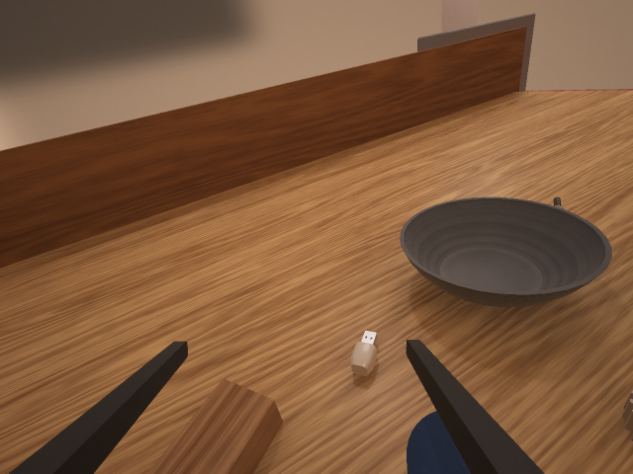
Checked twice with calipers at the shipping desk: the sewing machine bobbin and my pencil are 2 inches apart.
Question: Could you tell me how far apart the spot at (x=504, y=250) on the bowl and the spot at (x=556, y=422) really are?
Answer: They're about 6 inches apart.

